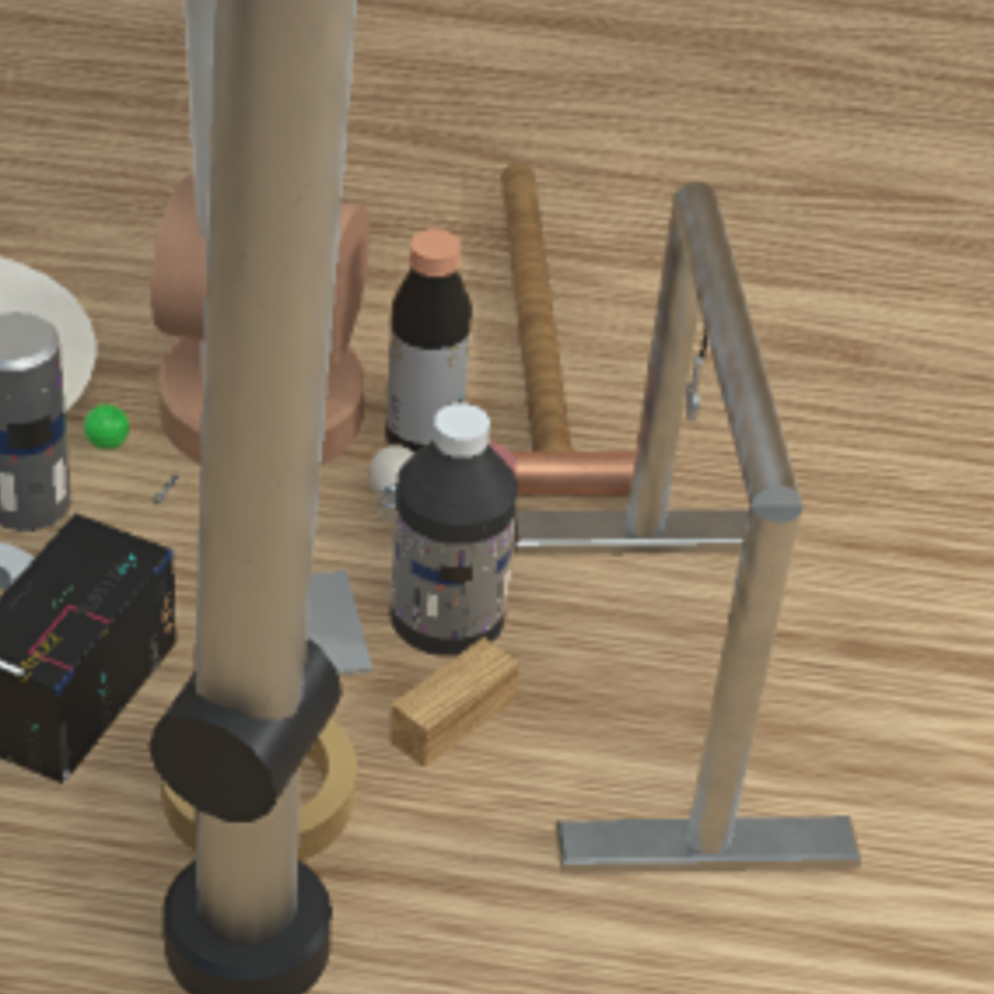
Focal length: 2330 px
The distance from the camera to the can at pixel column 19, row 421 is 1.36 m.
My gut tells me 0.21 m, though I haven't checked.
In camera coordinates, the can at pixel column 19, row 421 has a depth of 1.36 m.
